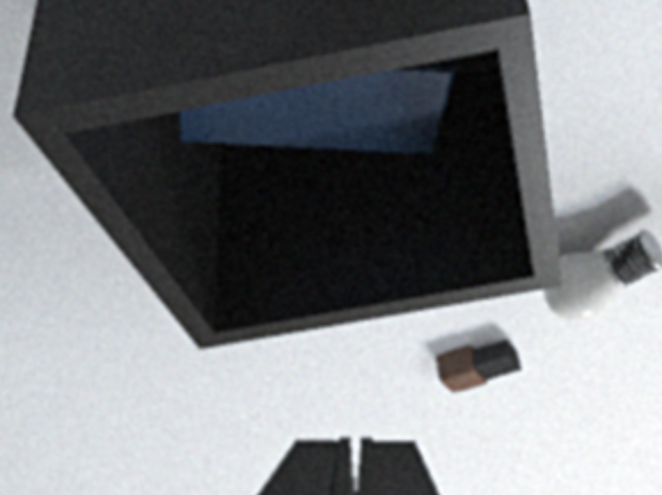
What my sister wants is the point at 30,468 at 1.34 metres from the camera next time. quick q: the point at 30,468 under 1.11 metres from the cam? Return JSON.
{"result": true}
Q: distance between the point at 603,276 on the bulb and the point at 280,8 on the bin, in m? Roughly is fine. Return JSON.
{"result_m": 0.2}
